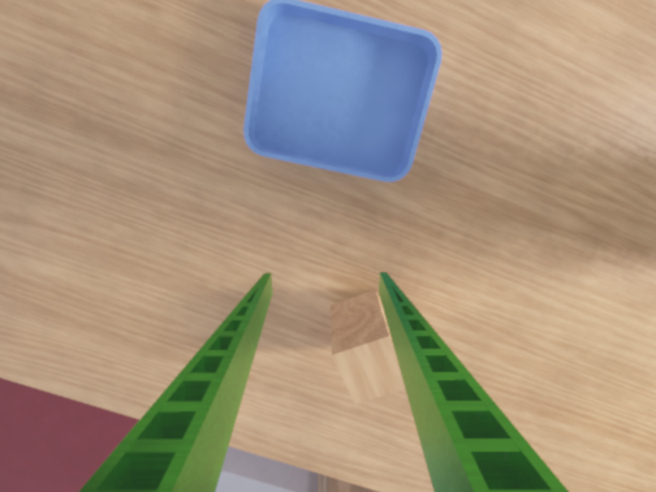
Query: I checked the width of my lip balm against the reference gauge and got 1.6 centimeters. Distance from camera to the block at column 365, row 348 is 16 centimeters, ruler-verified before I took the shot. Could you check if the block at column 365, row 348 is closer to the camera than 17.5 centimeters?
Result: Yes.
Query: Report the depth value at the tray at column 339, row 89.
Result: It's 15.6 centimeters away.
